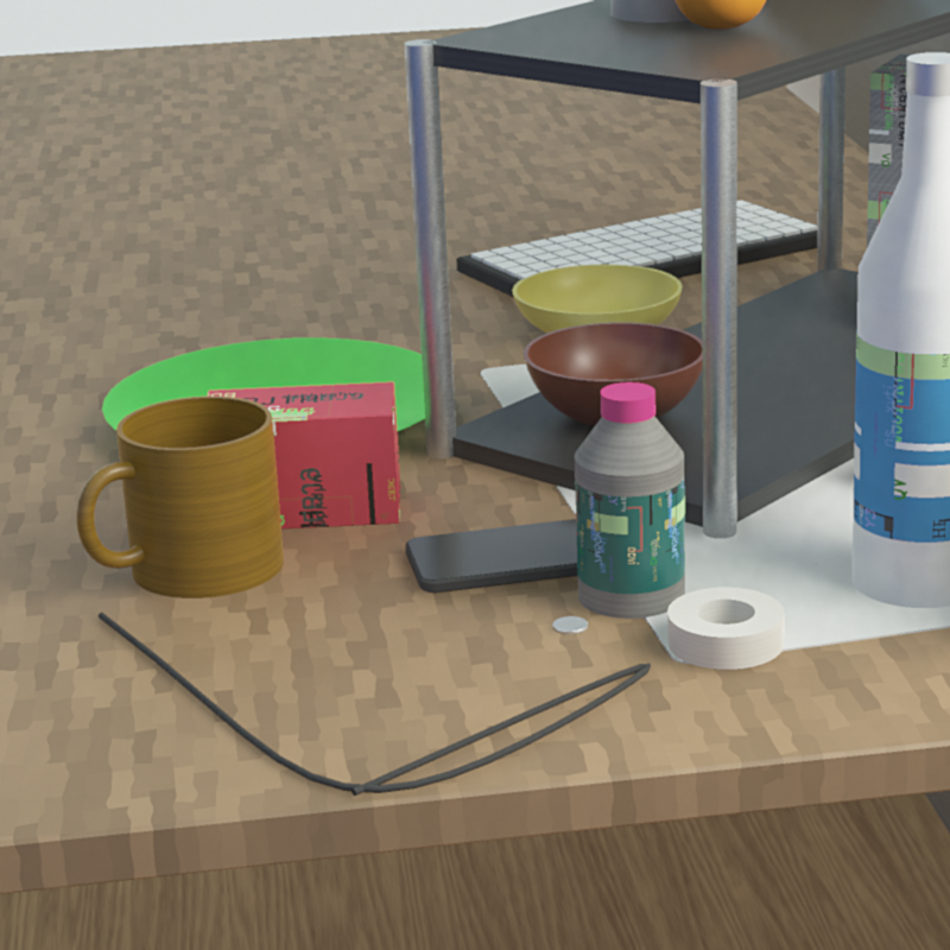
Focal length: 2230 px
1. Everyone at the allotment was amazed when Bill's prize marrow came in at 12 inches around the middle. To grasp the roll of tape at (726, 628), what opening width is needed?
2.4 inches.
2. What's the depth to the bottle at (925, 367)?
47 inches.
